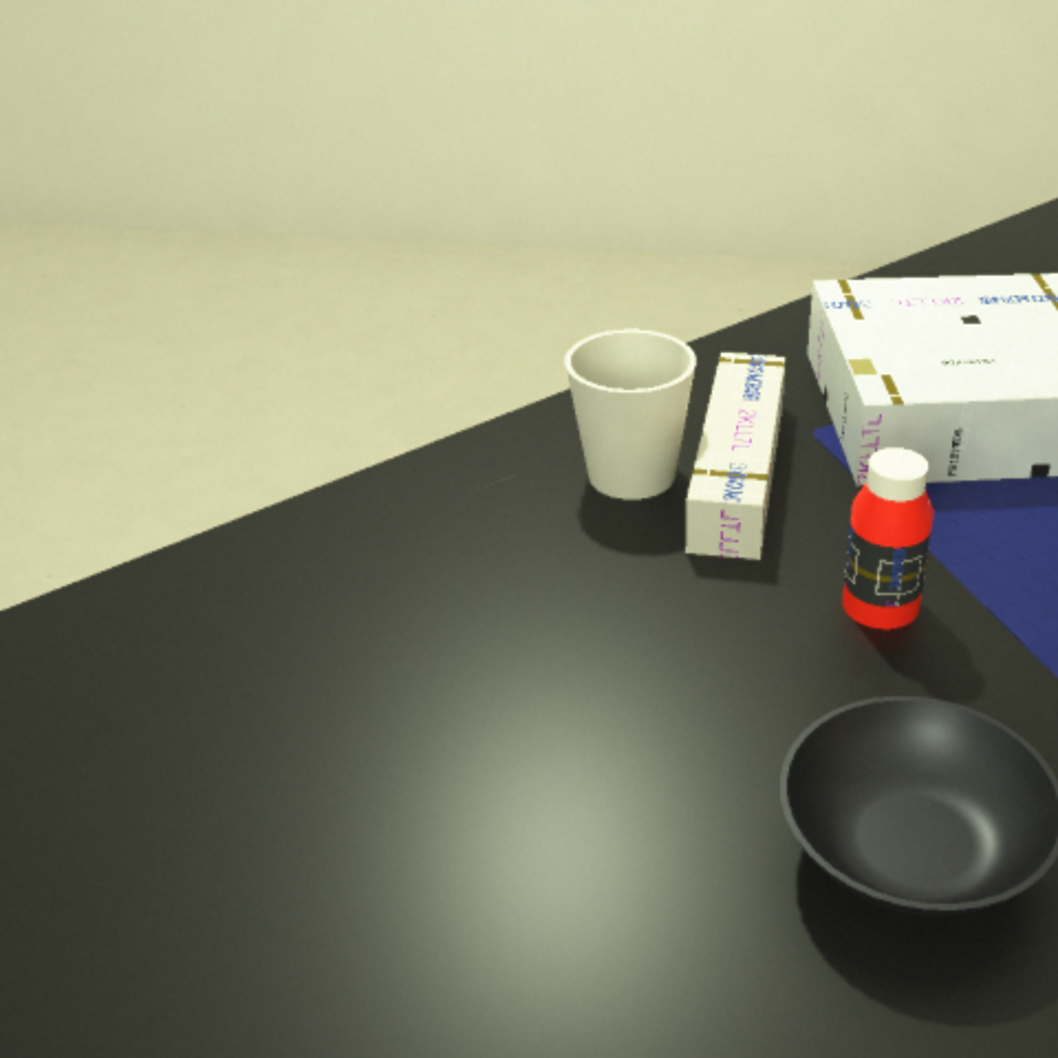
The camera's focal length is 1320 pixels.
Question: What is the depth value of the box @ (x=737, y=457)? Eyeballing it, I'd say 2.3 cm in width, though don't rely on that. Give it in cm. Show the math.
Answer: Actual size: about 4.4 cm
Opposite edges: (699, 450), (773, 460)
Size in pixels = sqrt((773 - 699)^2 + (460 - 450)^2) = 75 px
Depth = focal length * actual size / size in pixels = 1320 * 4.4 / 75 = 77.4 cm
